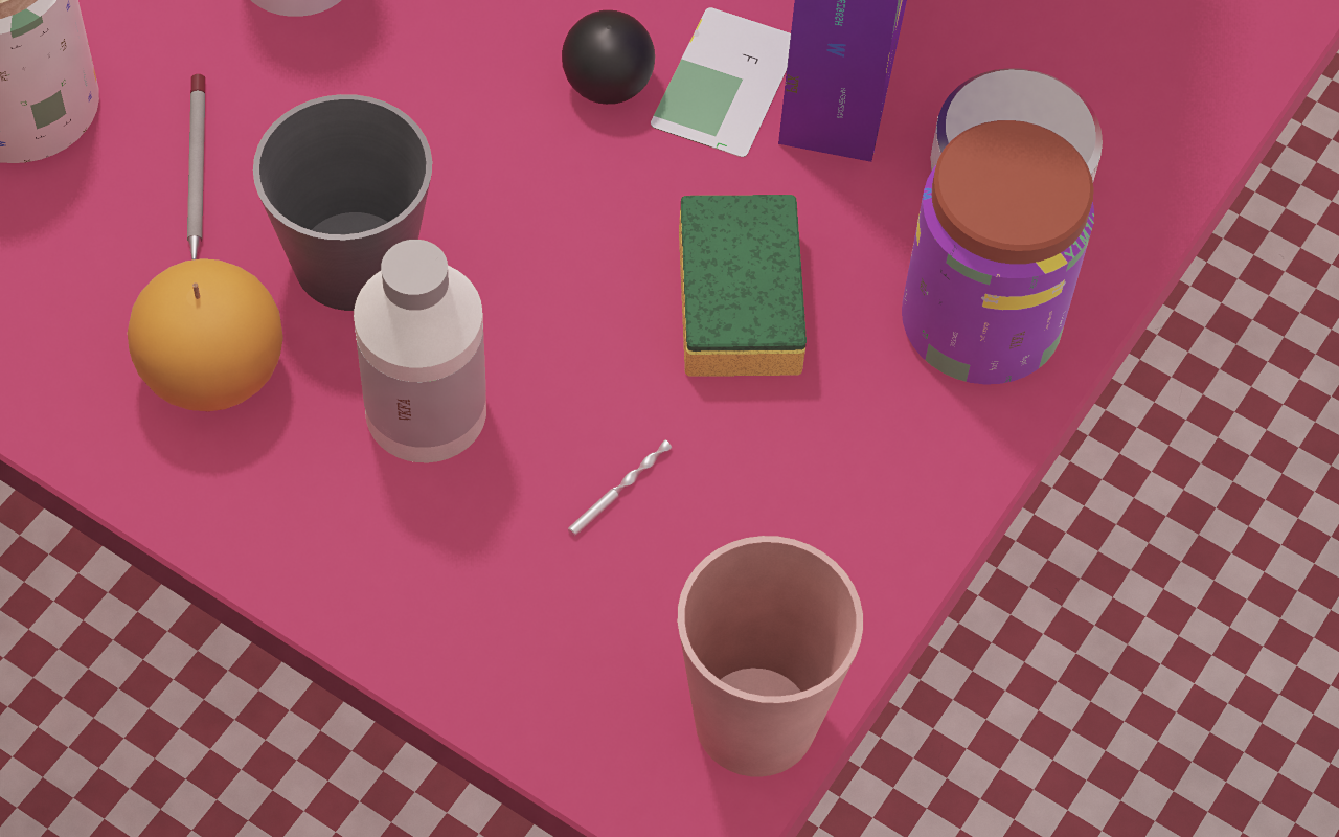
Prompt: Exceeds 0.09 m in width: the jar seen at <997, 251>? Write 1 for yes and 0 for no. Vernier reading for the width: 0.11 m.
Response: 1

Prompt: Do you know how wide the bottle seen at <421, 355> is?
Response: 0.08 m

